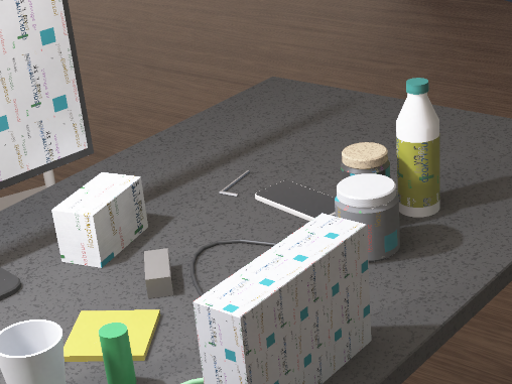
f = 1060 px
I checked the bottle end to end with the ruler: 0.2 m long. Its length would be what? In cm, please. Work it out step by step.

True size ≈ 20.0 cm, as given
So the length is 20.0 cm.
